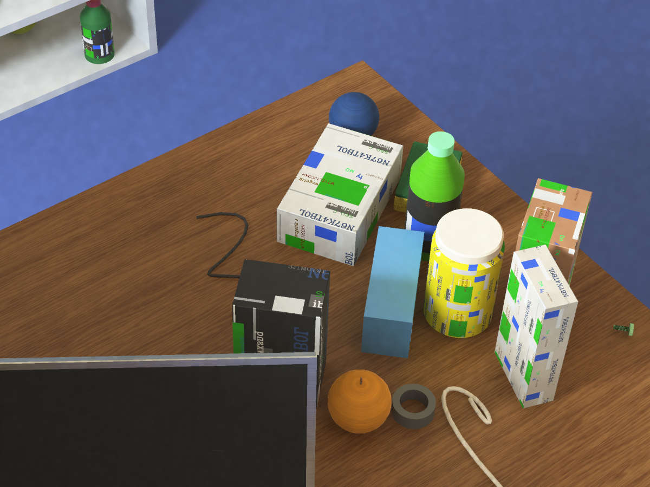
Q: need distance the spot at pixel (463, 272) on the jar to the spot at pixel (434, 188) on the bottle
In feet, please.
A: 0.4 ft.
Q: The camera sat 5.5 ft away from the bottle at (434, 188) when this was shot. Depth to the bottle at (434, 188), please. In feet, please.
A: 5.5 ft.
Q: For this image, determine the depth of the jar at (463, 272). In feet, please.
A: 5.2 ft.
